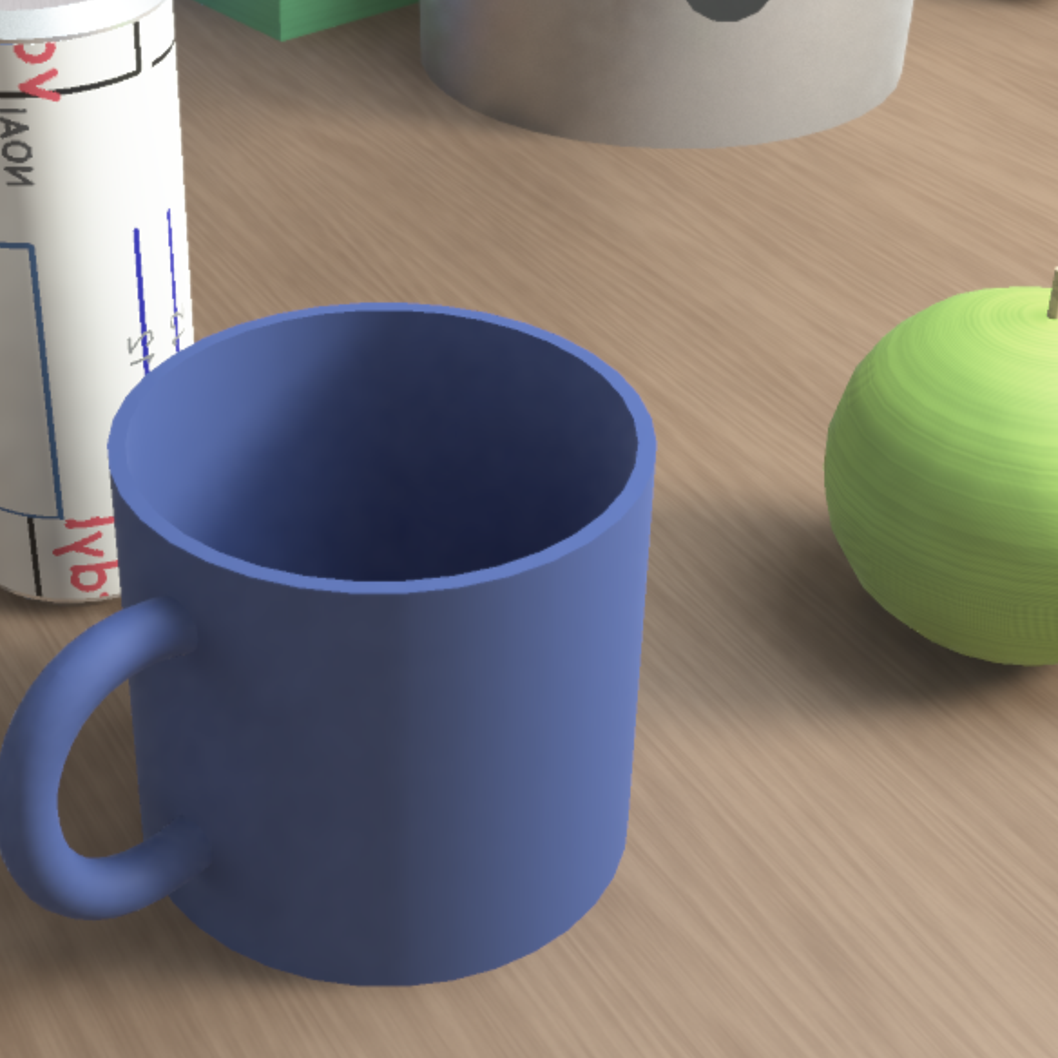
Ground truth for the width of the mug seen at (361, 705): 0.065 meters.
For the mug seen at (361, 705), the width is 0.065 meters.
